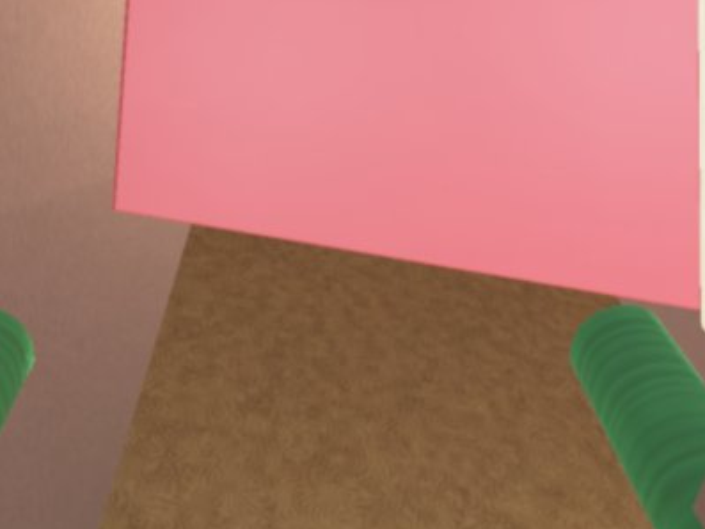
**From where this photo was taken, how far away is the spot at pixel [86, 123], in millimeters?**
1135

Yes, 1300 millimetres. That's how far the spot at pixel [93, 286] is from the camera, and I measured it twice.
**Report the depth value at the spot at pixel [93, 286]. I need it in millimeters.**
1300

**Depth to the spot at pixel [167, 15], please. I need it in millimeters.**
245

